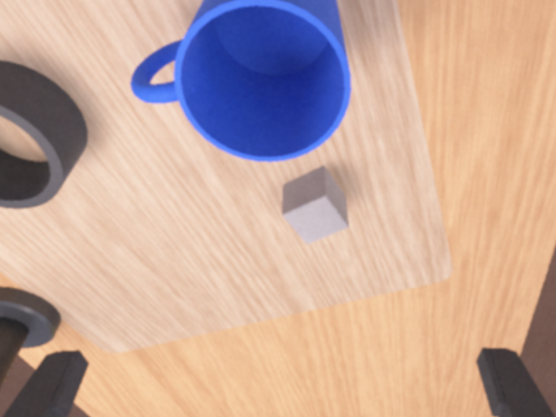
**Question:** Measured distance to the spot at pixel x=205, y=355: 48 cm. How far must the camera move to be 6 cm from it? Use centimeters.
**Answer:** 42 cm

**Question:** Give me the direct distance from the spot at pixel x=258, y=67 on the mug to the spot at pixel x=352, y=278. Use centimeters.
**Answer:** about 20.8 cm

